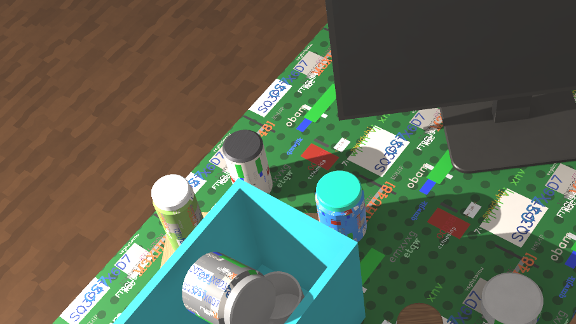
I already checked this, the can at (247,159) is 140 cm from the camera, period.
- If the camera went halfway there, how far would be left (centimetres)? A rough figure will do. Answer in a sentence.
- That comes to 70 cm.
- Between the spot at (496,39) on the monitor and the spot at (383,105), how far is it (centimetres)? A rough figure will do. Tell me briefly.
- 21 cm
